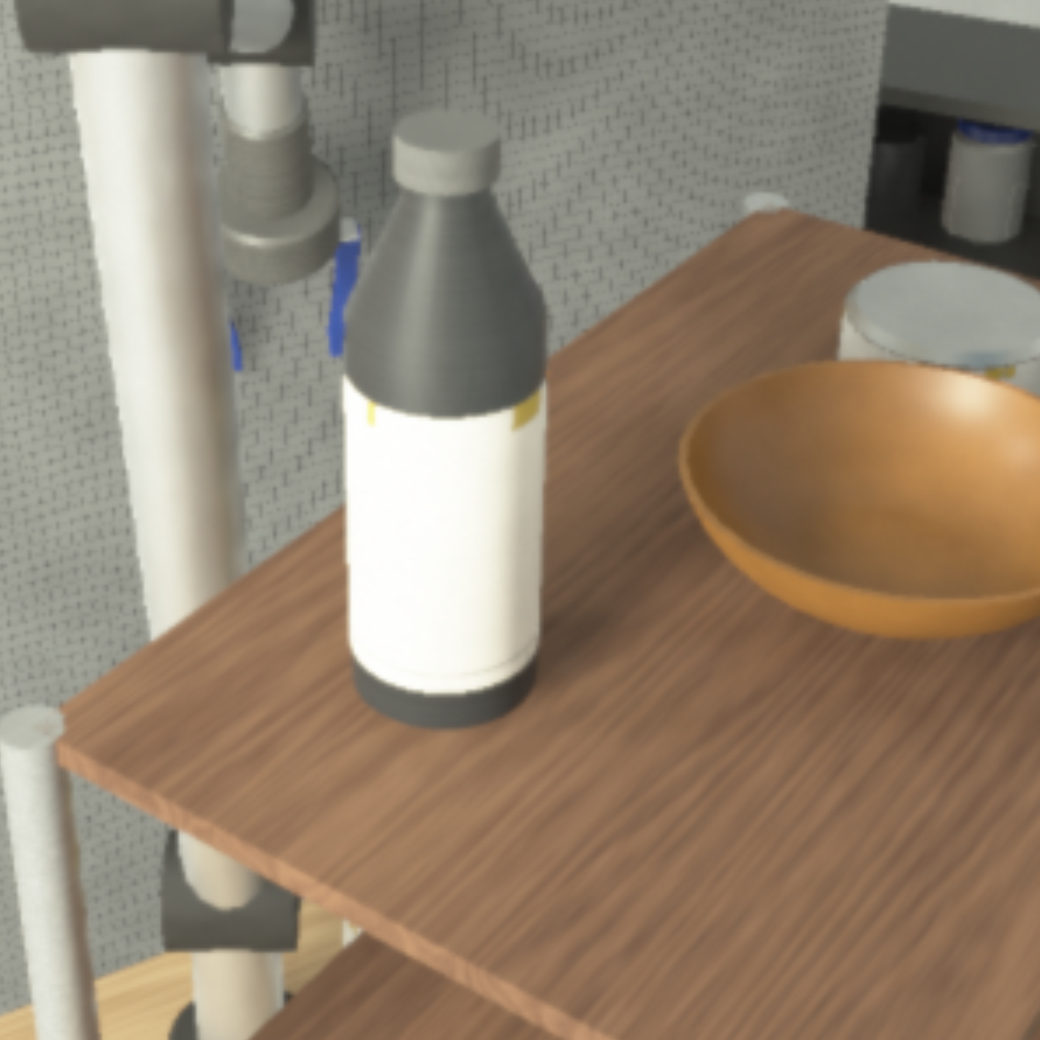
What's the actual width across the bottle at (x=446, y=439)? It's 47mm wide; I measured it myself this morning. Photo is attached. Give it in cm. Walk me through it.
Physical size ~ 4.7 cm (from the question)
Answer: 4.7 cm
